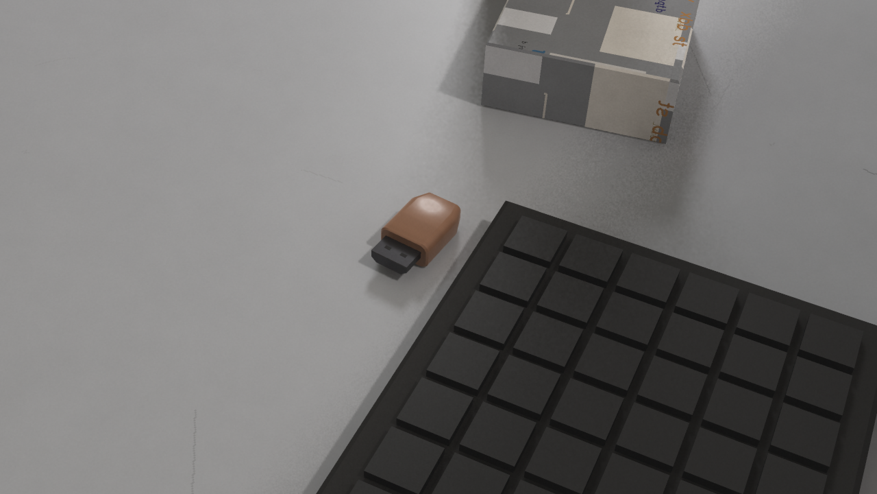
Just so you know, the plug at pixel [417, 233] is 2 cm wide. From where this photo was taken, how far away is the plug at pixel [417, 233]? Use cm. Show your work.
Physical size = 2.0 cm (given)
Edges: (396, 213), (437, 254)
Size in pixels = √((437 − 396)² + (254 − 213)²) = 58 px
Focal length ≈ 1090 px
Distance from the camera = focal length × physical size / size in pixels = 1090 × 2.0 / 58 = 37.6 cm
